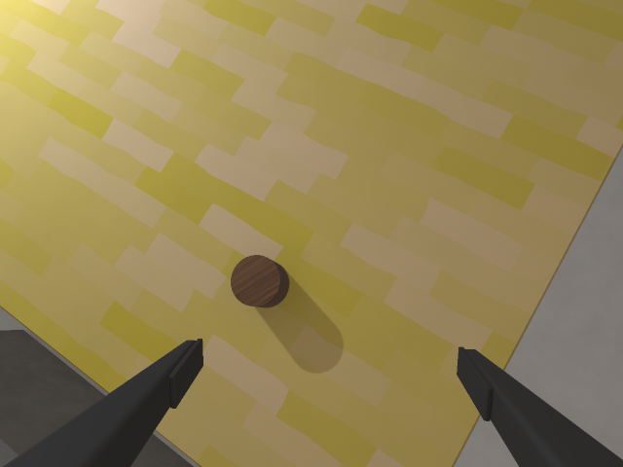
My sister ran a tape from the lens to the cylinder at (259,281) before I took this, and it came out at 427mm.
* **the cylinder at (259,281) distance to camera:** 427mm.
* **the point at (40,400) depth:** 1172mm.
